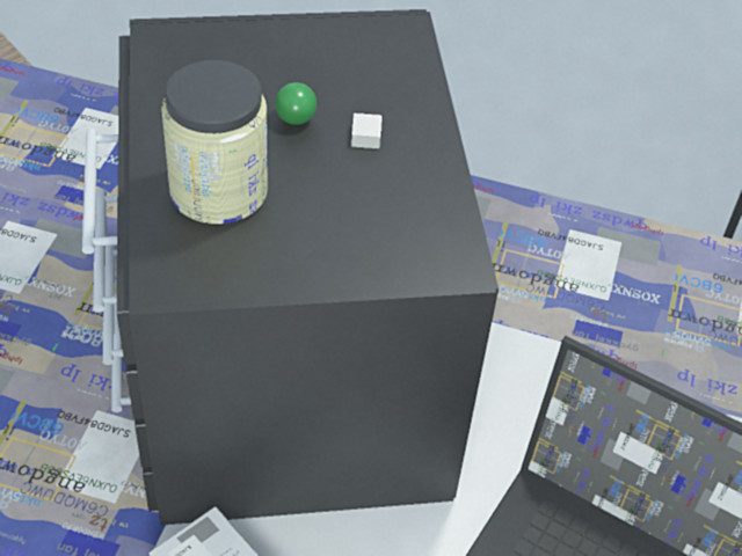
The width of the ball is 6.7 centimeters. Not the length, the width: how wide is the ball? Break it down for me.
Real size ≈ 6.7 cm (your figure)
Answer: 6.7 cm
